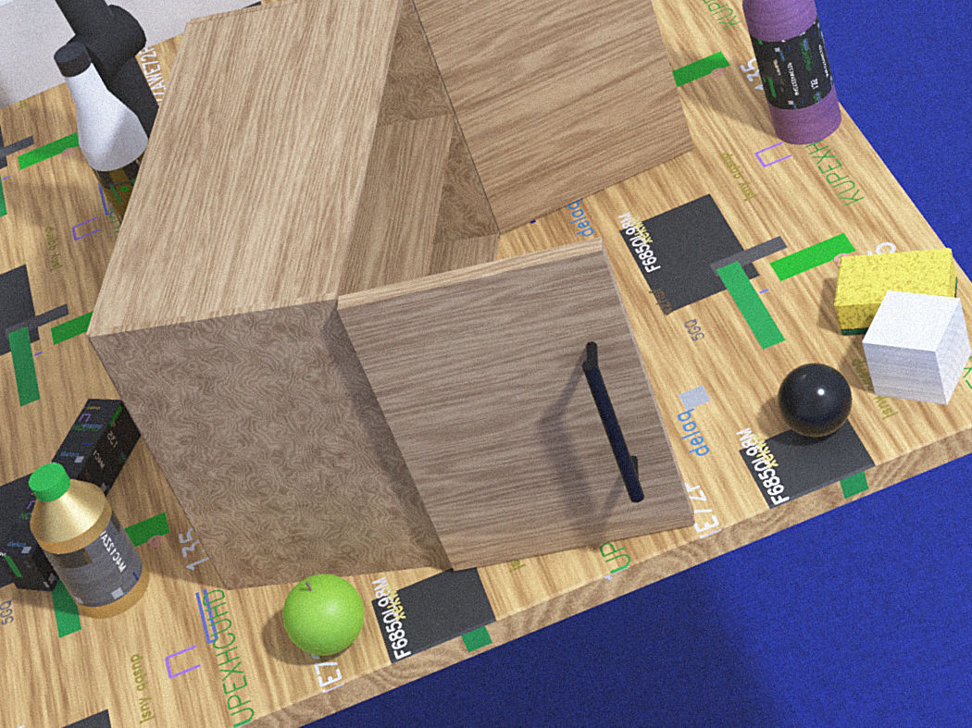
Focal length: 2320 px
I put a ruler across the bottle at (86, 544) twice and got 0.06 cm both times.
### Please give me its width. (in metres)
That 0.06 cm doesn't fit this picture. I'd estimate 0.06m.

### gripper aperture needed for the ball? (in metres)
0.06m

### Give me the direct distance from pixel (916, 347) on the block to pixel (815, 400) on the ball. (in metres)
0.09m

